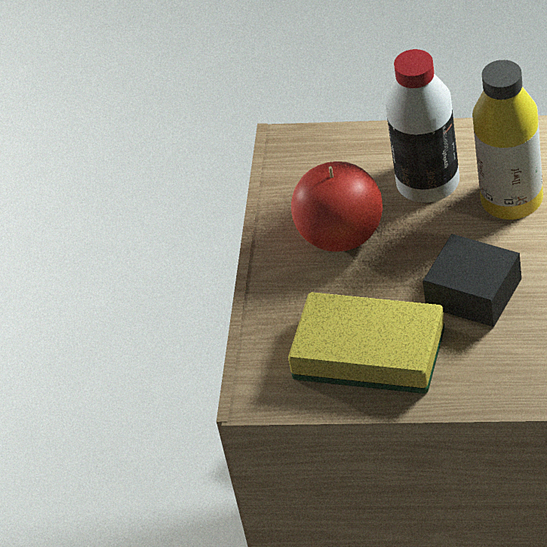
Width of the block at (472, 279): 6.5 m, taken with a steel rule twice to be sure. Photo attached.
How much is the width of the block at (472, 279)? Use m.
6.5 m can't be right. It looks like about 0.07 m.
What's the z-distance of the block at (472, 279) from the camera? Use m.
1.69 m
